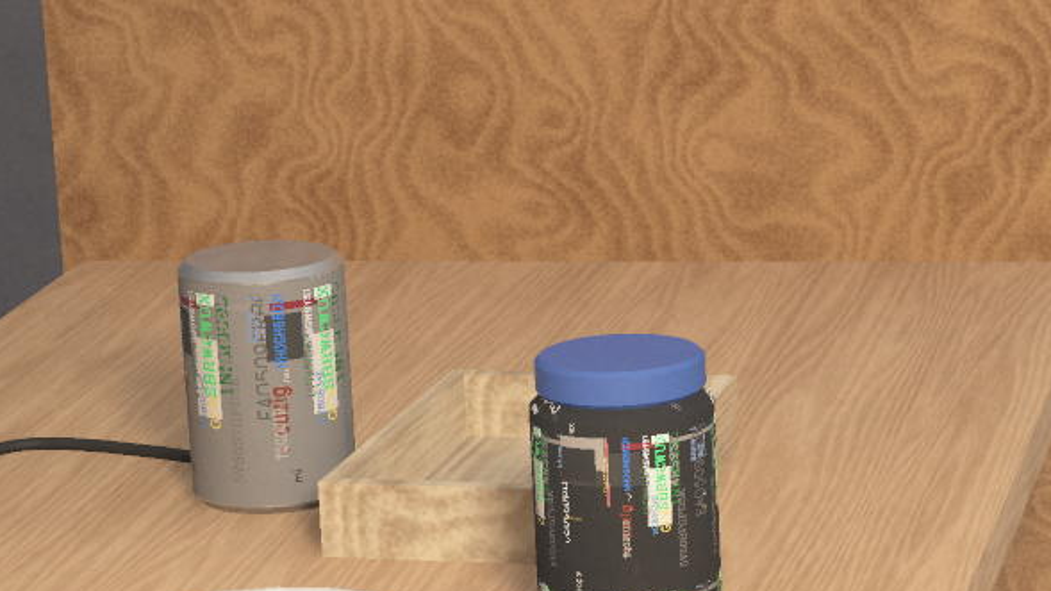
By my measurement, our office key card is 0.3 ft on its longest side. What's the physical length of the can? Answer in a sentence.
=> The span of the can along its longest direction is 0.4 ft.
